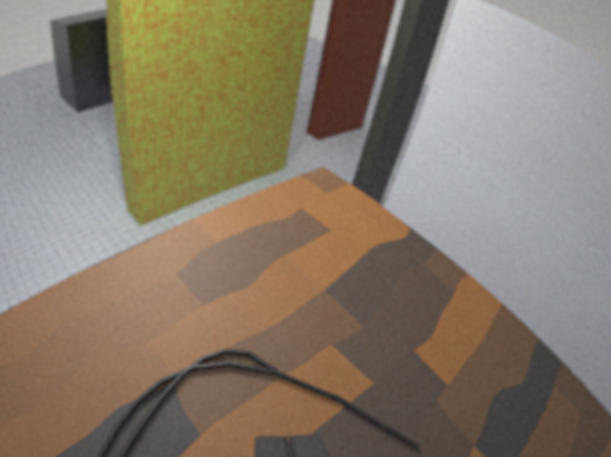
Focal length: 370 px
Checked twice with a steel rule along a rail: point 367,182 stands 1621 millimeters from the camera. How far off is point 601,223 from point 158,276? approx. 547 millimeters
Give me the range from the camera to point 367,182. 1621 millimeters
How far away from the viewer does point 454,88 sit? approx. 503 millimeters
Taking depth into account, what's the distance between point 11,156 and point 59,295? approx. 2214 millimeters
